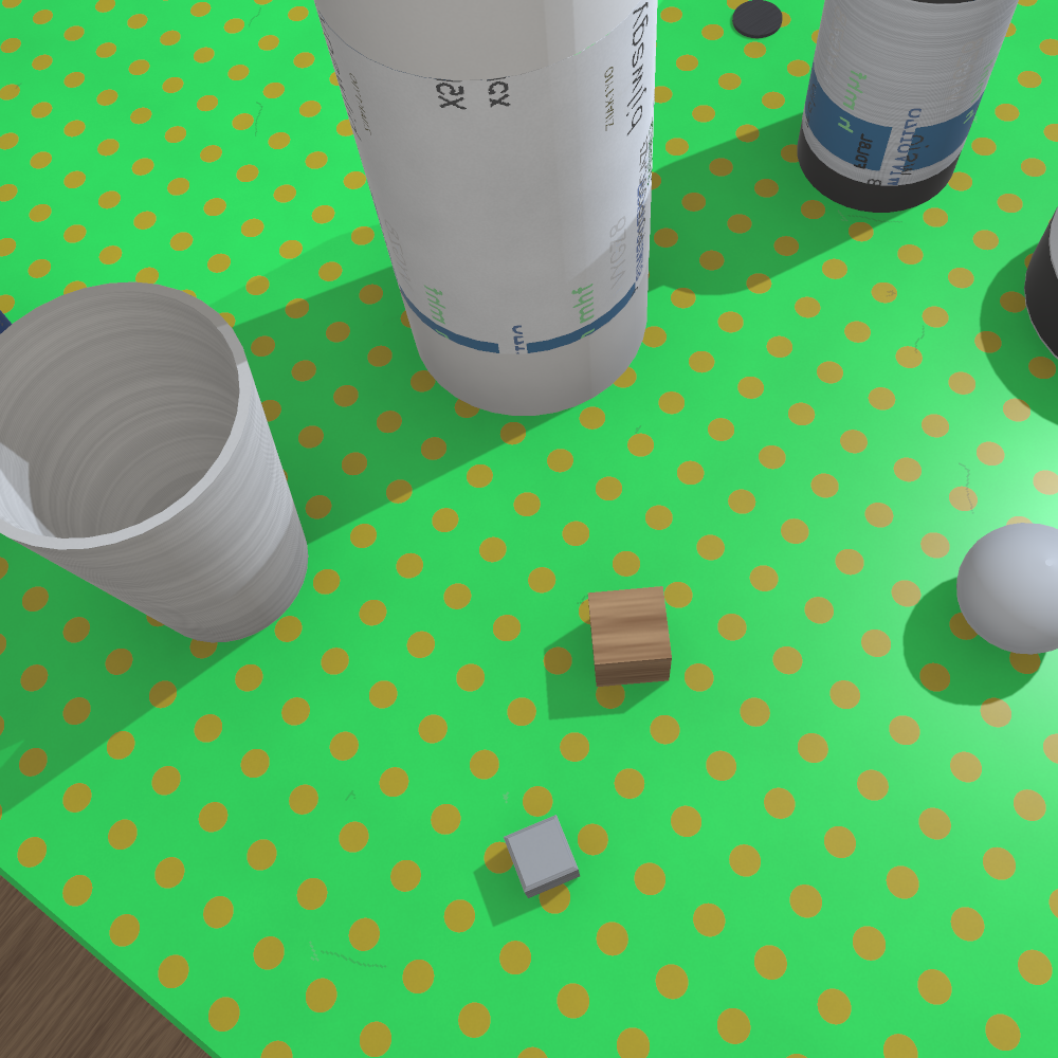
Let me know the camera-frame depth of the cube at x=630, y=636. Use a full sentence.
The z-distance from the camera to the cube at x=630, y=636 is 0.343m.
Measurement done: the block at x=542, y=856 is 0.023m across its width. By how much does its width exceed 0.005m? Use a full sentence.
That would be 0.018m.
